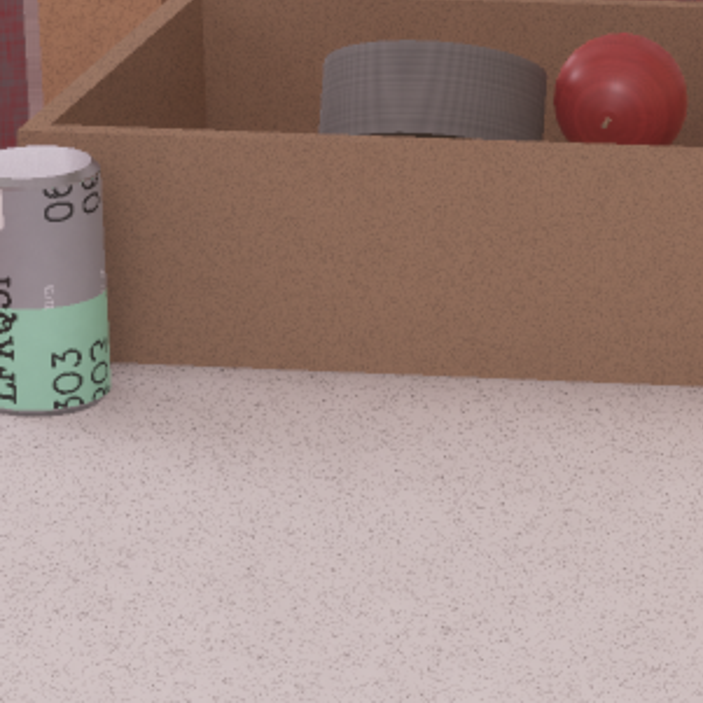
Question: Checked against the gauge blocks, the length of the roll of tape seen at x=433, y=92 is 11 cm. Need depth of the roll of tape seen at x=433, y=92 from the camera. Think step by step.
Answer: Physical span ≈ 11.0 cm (your figure)
Endpoints: (324, 85), (545, 93)
Apparent span = √((545 − 324)² + (93 − 85)²) = 221 px
Focal length ≈ 5670 px
Depth = focal length × physical span / apparent span = 5670 × 11.0 / 221 = 282.2 cm
